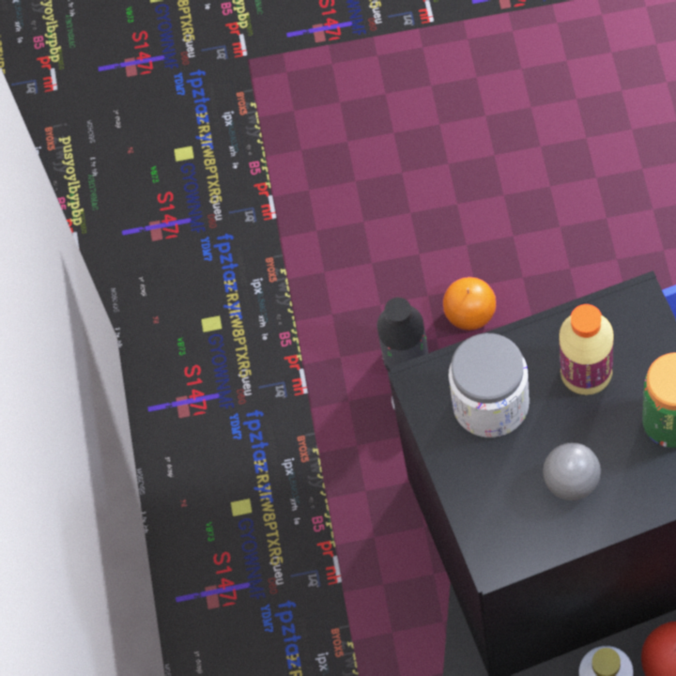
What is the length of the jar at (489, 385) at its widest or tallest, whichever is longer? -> 0.11m.
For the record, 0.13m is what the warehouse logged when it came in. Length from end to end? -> 0.13m.
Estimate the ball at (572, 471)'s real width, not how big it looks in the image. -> 0.07m.
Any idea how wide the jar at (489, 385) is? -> 0.09m.
